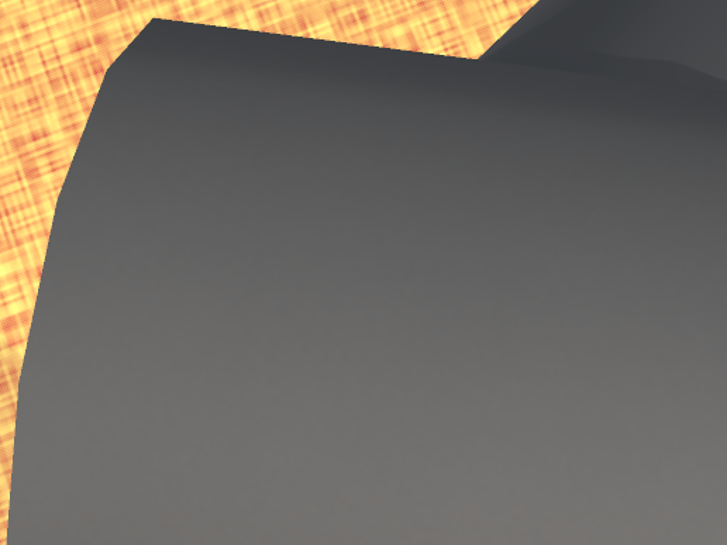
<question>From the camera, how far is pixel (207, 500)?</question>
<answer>approximately 153 millimetres</answer>
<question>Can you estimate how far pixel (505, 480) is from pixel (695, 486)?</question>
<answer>approximately 15 millimetres</answer>
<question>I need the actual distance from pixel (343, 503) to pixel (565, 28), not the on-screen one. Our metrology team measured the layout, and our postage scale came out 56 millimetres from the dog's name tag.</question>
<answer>approximately 76 millimetres</answer>
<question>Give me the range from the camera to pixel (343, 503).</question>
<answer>approximately 152 millimetres</answer>
